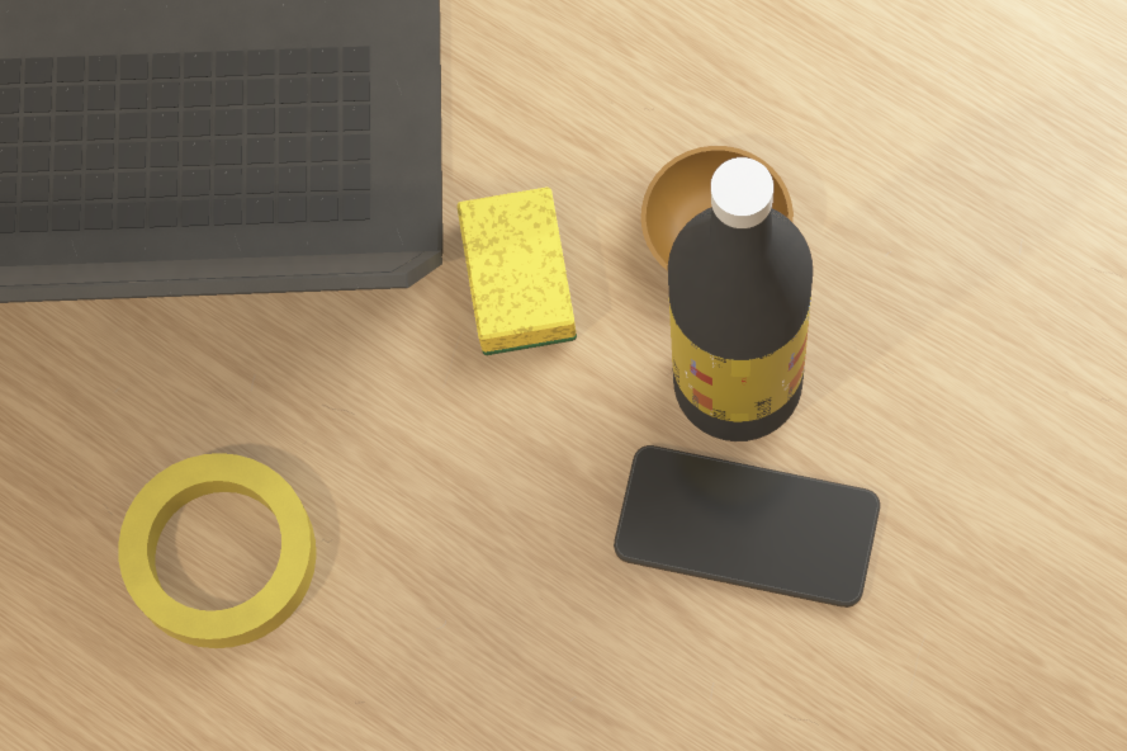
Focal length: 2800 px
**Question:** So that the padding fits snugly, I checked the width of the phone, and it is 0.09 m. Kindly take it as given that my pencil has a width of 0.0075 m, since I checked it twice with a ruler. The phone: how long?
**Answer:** 0.19 m

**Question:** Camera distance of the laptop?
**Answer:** 2.15 m

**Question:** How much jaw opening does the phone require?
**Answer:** 0.09 m

